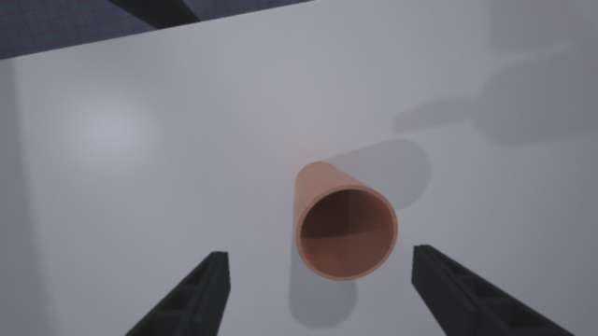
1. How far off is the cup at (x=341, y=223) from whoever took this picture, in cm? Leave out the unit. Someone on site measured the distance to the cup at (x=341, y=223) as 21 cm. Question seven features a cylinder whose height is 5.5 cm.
21
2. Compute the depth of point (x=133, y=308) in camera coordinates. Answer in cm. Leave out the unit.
25
